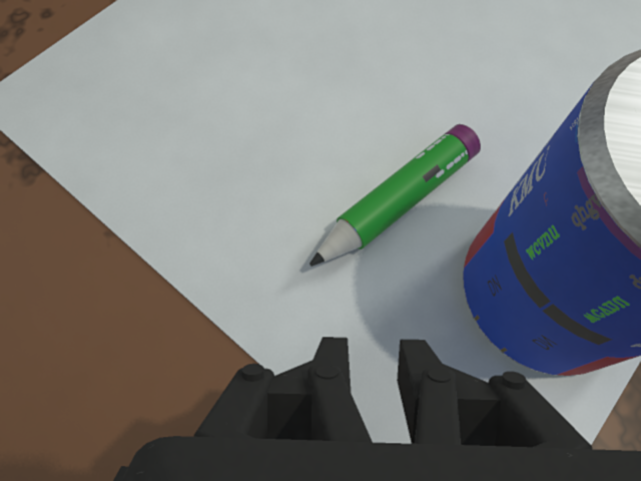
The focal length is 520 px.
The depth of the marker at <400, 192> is 22.3 centimeters.
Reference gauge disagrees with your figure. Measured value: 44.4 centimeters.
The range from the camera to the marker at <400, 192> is 44.4 centimeters.
